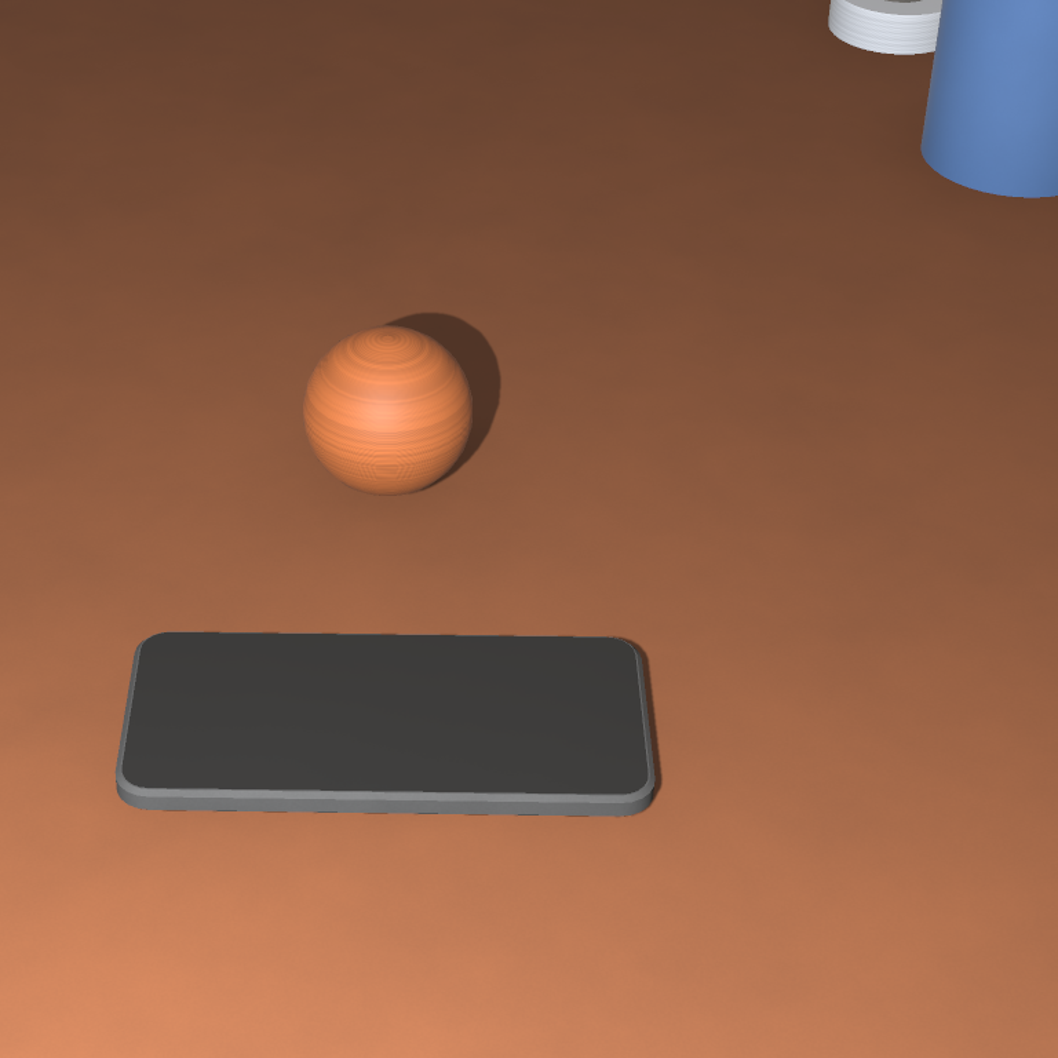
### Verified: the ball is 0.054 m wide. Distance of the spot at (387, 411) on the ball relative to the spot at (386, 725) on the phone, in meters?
0.116

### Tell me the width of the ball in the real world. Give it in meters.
0.054

